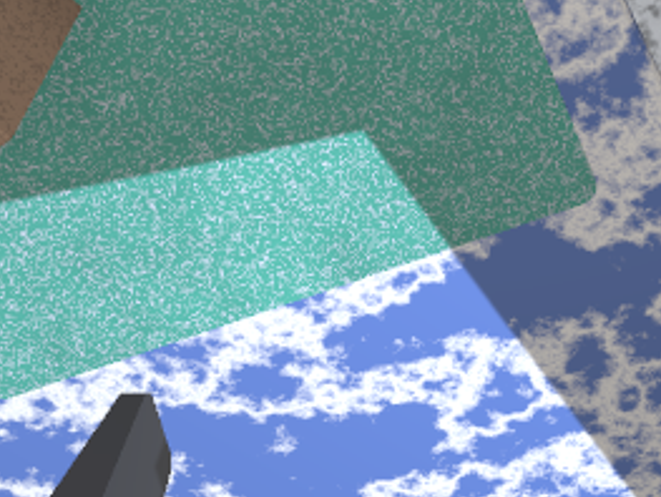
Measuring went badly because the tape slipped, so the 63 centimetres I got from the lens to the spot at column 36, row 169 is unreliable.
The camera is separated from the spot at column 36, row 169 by 42.6 centimetres.
